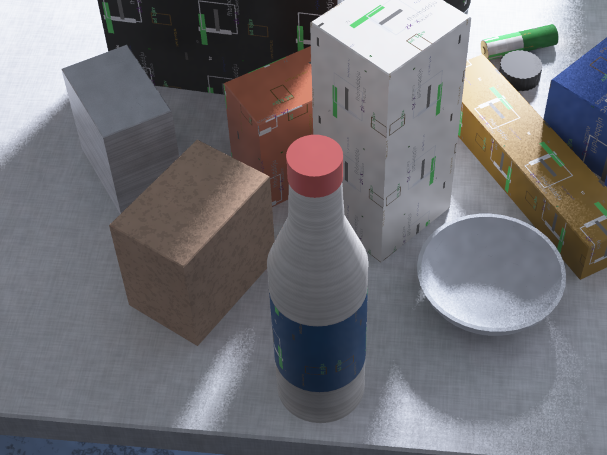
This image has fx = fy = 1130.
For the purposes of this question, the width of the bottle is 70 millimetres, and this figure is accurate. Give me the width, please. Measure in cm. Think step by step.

Physical size = 7.0 cm (as stated)
So the width is 7.0 cm.
